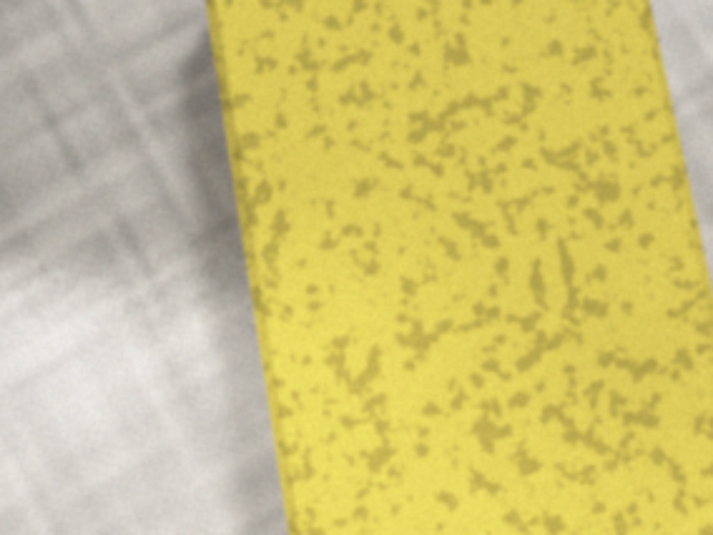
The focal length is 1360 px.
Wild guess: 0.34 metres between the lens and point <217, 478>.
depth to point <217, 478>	0.25 metres
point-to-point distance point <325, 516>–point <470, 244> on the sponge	0.05 metres
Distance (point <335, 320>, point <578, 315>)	0.04 metres
